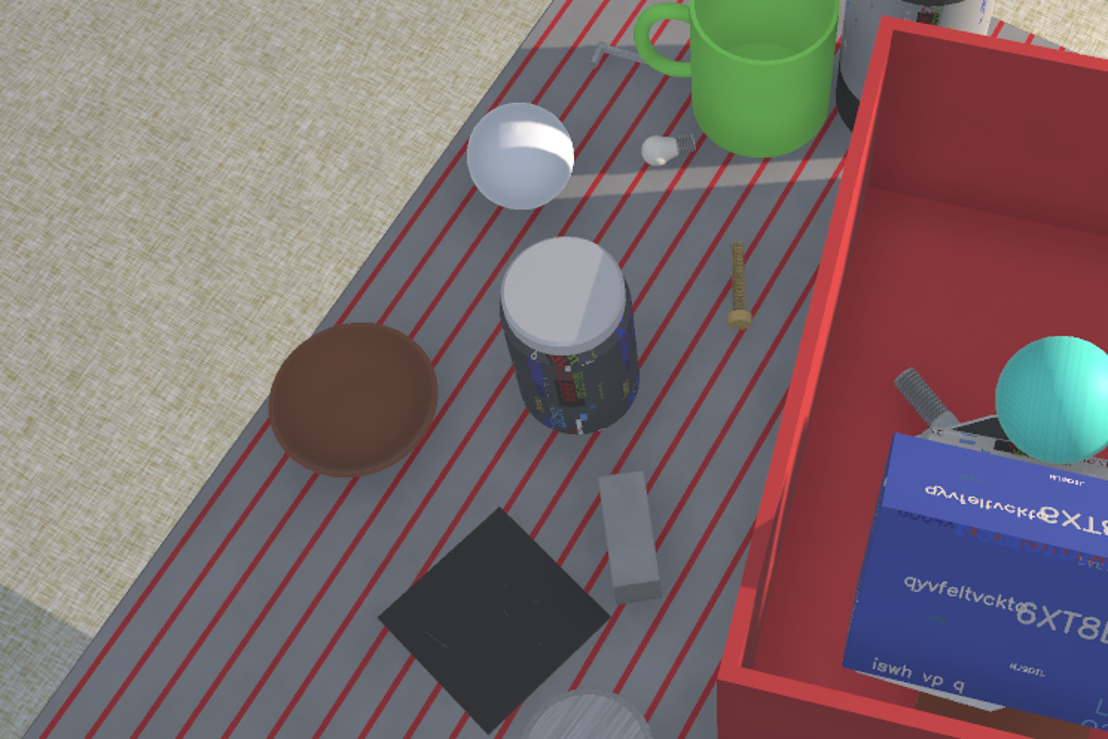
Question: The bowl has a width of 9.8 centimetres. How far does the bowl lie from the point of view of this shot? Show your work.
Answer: Physical span ≈ 9.8 cm (given)
Edge pixels: (269, 399), (436, 399)
Span in pixels = 436 - 269 = 167 px
Focal length ≈ 1620 px
Distance = focal length × physical span / span in pixels = 1620 × 9.8 / 167 = 95.1 cm
